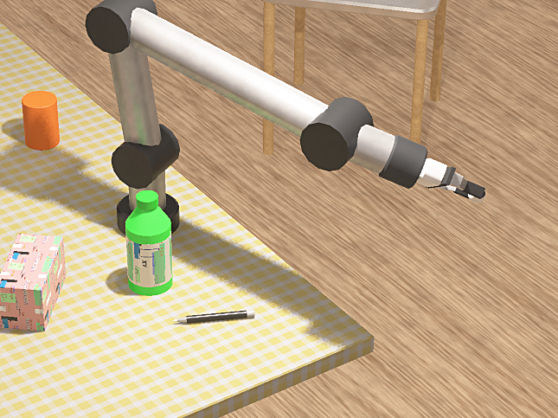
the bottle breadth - 0.2 ft
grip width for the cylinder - 0.2 ft
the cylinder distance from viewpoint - 8.8 ft
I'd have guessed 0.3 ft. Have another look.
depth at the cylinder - 8.8 ft
